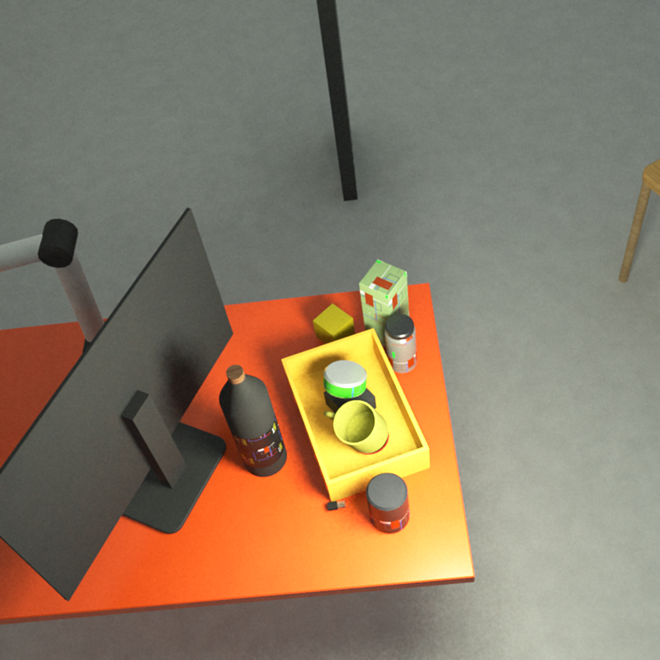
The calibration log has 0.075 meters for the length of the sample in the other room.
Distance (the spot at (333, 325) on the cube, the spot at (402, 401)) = 0.24 meters
